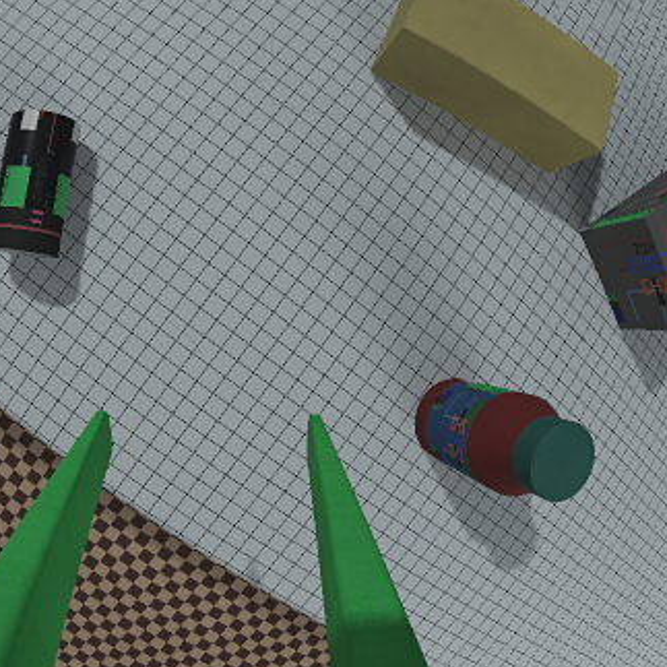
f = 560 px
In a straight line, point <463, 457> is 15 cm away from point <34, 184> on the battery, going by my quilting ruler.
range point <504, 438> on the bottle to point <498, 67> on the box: 11.5 cm.
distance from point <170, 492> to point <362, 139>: 13.9 cm.
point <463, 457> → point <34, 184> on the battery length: 15 cm.
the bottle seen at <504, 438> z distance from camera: 14.6 cm.
